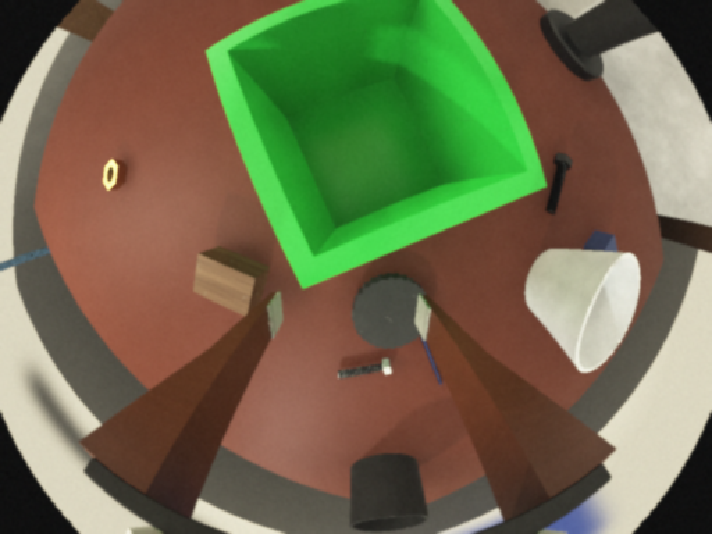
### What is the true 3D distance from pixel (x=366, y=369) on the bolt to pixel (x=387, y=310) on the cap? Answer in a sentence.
My estimate is 5 centimeters.

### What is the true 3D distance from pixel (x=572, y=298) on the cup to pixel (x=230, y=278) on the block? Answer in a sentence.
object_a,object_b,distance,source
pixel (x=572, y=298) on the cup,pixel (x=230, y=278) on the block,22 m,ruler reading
Roughly 22 centimeters. The 22 m figure must have the wrong number or unit.

